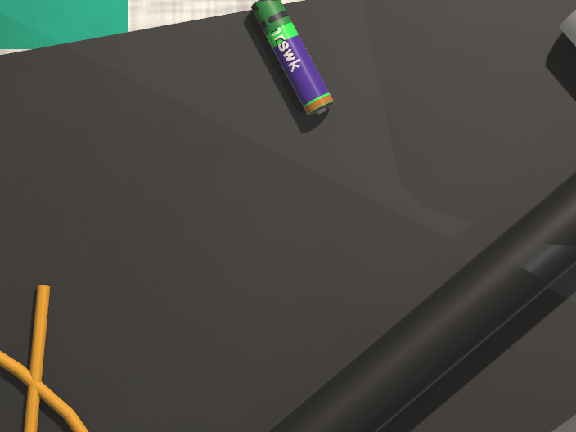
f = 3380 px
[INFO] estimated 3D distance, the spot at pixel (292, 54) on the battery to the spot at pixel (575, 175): 10.8 centimetres
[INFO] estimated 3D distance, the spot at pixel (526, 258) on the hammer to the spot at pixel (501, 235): 1.5 centimetres
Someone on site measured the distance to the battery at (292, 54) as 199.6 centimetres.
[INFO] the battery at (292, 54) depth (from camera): 199.6 centimetres
